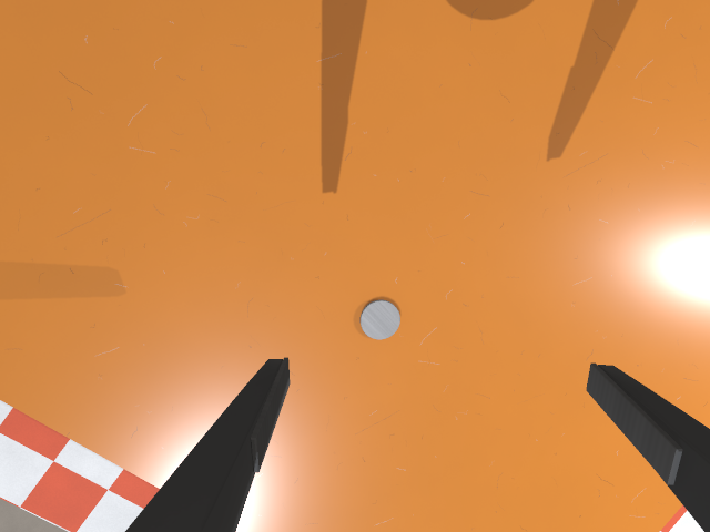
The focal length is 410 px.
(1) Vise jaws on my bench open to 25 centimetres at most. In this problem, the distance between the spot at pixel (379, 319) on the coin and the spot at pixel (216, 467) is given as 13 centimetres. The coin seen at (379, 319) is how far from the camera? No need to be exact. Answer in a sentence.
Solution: That's 21 centimetres.
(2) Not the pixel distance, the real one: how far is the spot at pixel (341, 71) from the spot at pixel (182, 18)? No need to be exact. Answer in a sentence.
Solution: It comes to 7 centimetres.
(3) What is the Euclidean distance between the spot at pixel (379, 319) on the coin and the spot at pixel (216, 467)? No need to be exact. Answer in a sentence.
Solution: I get 13 centimetres.
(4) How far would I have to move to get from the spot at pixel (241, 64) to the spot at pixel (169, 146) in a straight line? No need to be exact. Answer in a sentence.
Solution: It comes to 5 centimetres.
